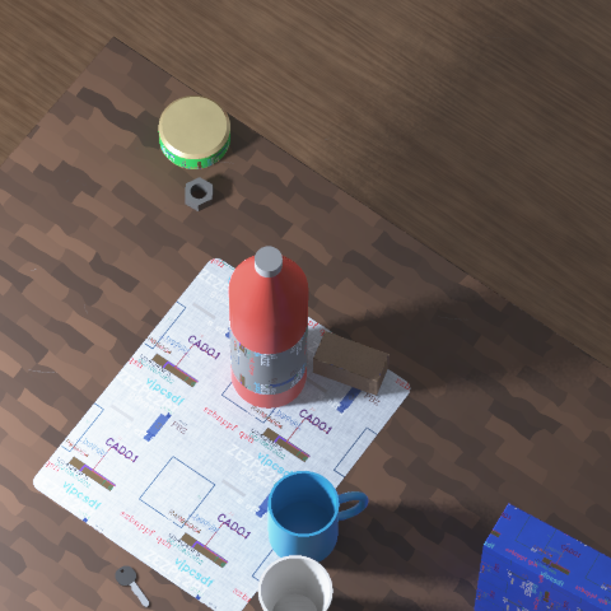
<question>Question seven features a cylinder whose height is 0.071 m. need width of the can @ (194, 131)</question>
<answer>Around 0.08 m.</answer>
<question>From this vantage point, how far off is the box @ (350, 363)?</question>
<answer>Around 4.18 m.</answer>
